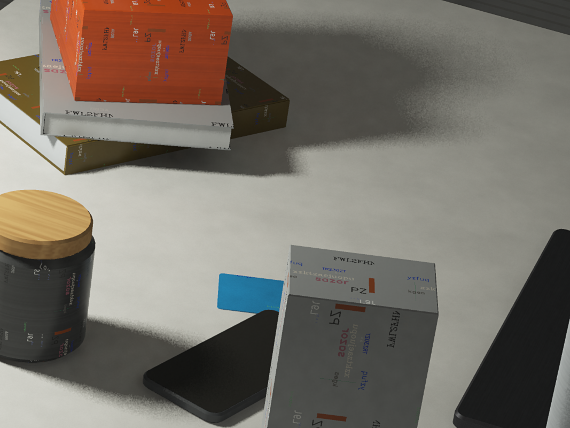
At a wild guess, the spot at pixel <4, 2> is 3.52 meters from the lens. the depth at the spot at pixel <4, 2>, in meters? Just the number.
3.92
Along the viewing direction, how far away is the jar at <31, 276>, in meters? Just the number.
1.77
